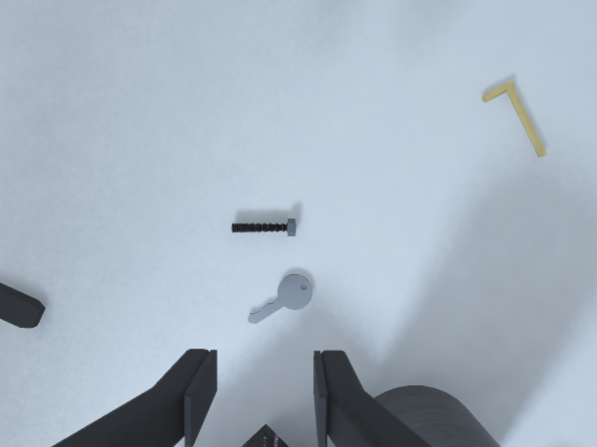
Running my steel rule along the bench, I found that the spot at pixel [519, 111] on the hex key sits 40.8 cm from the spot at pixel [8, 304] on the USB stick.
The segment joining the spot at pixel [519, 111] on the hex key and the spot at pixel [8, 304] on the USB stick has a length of 40.8 cm.
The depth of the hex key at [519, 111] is 28.3 cm.
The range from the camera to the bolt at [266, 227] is 27.8 cm.
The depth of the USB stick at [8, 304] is 27.5 cm.
